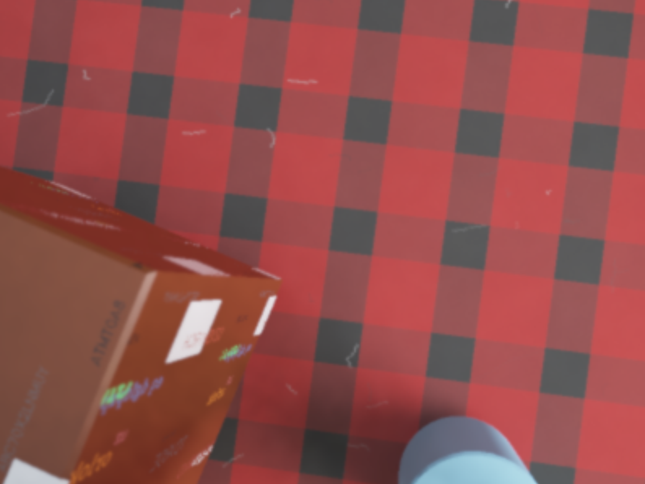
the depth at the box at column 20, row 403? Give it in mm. 87 millimetres
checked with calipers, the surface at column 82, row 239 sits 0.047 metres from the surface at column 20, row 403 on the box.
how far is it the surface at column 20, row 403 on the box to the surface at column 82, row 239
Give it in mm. 47 millimetres
